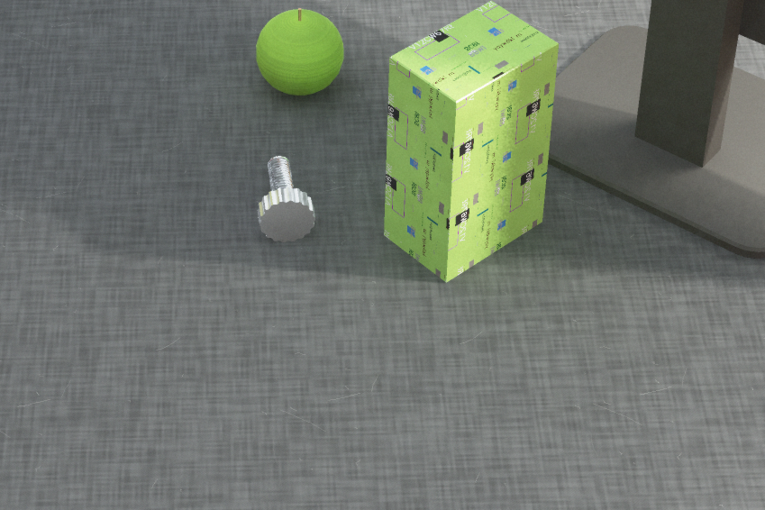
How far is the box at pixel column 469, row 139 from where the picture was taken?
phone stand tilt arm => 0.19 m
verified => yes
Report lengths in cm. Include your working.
Actual span ≈ 18.2 cm
Edges: (453, 277), (478, 8)
Span in pixels = √((478 − 453)² + (277 − 8)²) = 270 px
Focal length ≈ 2210 px
Distance from the camera = focal length × actual span ÷ span in pixels = 2210 × 18.2 ÷ 270 = 149.0 cm
